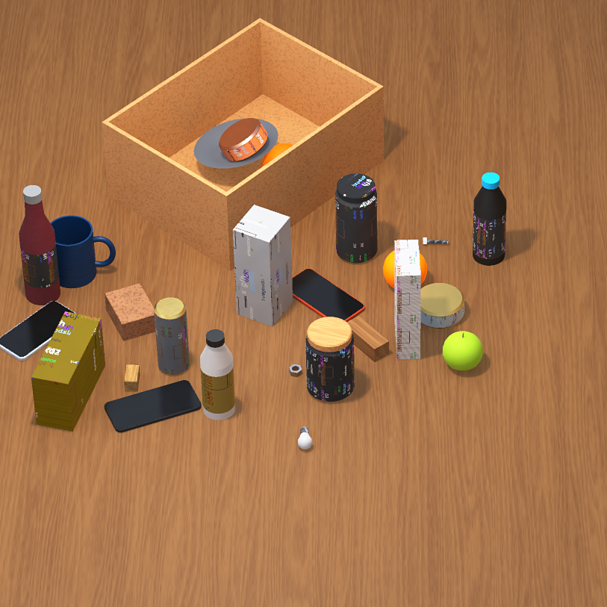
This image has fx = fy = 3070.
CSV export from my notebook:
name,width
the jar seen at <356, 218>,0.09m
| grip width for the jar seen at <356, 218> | 0.09m |
